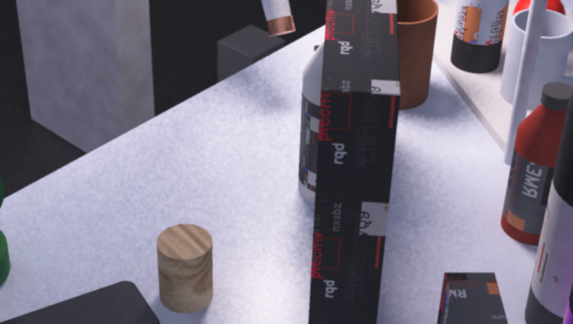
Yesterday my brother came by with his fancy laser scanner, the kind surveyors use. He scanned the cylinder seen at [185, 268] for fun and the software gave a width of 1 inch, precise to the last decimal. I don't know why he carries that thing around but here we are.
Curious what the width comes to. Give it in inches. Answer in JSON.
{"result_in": 1}

